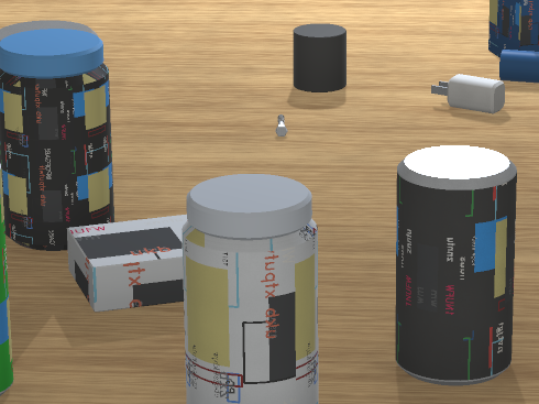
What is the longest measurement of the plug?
0.06 meters.
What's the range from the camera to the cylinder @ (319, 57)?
1.78 meters.
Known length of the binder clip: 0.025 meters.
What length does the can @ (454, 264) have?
0.13 meters.
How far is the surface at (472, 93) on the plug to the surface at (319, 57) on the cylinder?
0.13 meters.
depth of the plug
1.73 meters.
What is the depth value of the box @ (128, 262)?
1.36 meters.
